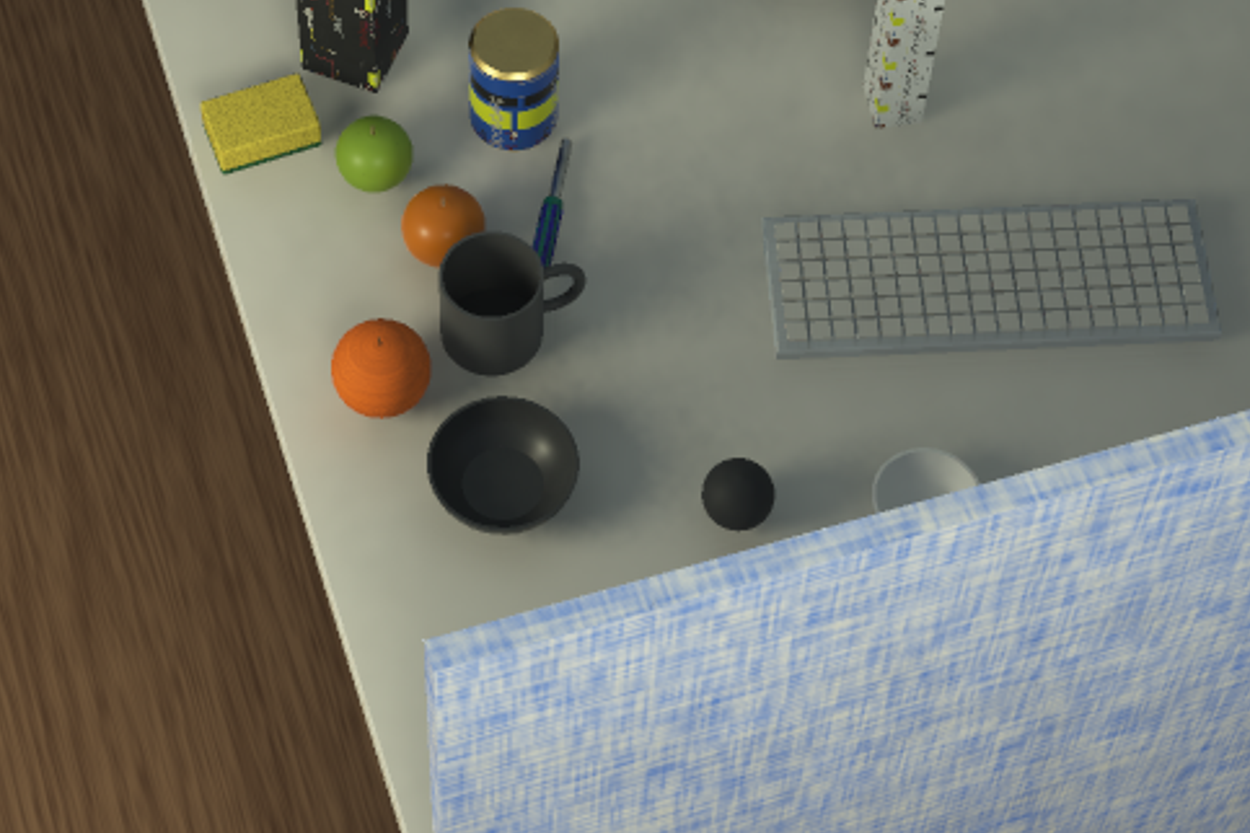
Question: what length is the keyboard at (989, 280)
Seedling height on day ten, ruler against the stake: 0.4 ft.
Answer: 1.2 ft

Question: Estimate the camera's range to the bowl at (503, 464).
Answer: 8.4 ft

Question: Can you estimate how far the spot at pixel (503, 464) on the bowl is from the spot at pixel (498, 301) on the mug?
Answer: 0.5 ft

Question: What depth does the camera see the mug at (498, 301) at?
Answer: 8.7 ft

